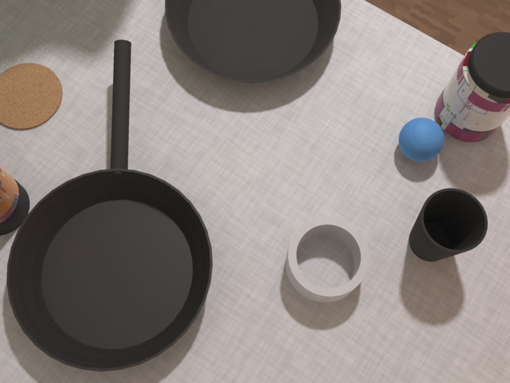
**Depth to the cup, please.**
About 762 millimeters.

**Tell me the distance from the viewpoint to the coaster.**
About 831 millimeters.

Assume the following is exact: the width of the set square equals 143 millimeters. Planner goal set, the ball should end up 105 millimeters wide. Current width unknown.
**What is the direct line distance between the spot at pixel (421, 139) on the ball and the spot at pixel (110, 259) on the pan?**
About 414 millimeters.

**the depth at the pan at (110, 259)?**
About 760 millimeters.

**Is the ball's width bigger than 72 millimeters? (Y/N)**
N.

